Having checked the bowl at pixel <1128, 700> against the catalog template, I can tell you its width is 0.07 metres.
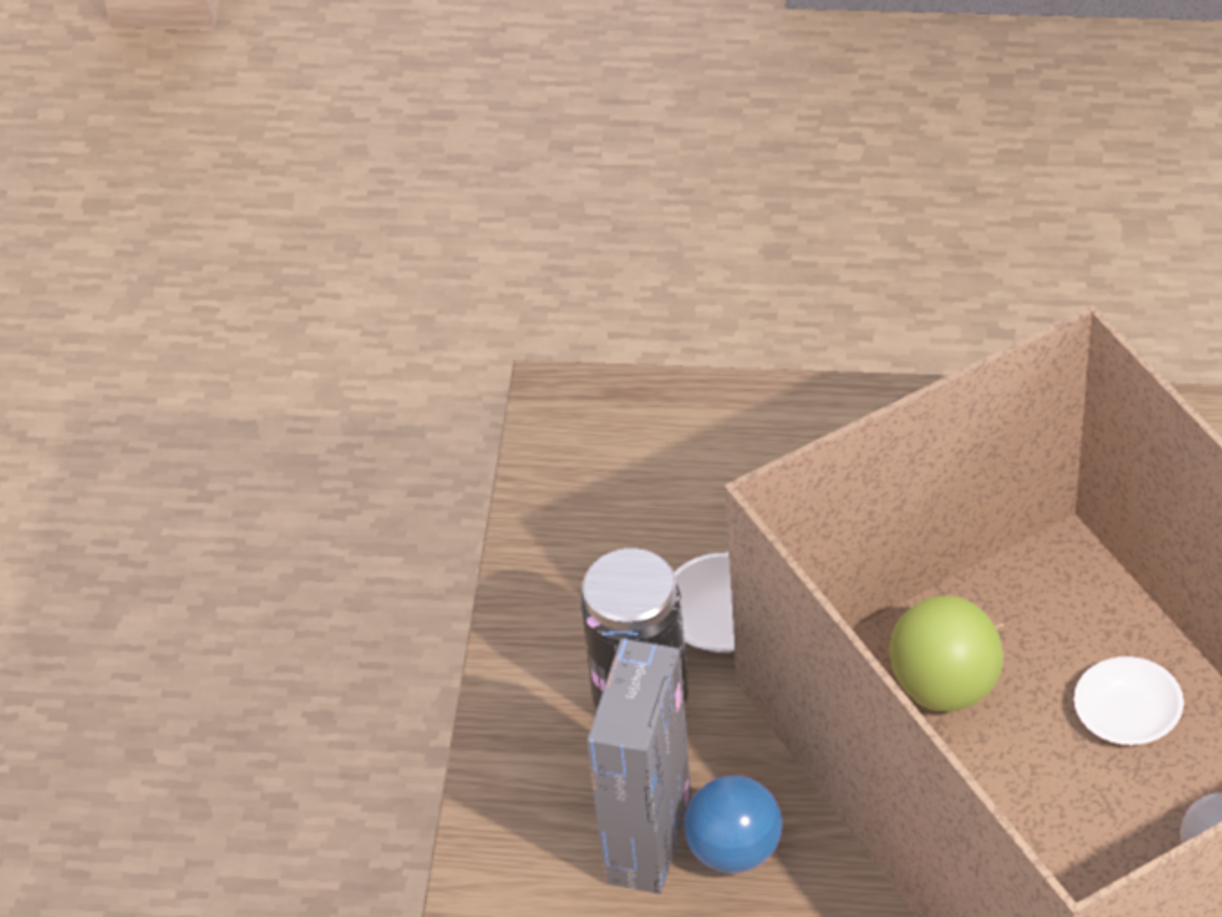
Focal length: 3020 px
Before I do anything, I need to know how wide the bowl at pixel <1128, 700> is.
0.07 metres.

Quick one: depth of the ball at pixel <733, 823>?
Around 1.92 metres.

